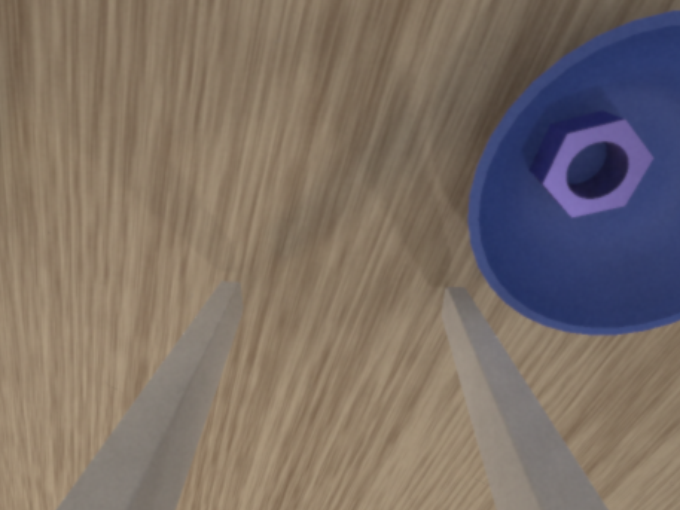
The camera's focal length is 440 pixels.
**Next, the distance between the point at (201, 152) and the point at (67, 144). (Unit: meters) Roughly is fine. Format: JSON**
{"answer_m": 0.05}

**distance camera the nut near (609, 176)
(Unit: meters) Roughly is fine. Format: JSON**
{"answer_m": 0.13}

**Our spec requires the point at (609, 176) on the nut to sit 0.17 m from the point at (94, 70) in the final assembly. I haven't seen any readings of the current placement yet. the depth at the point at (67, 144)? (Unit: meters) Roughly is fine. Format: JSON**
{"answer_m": 0.15}

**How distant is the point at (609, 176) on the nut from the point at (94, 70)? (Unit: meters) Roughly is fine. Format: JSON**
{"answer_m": 0.16}

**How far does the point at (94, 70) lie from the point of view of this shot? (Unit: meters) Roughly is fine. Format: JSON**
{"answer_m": 0.14}

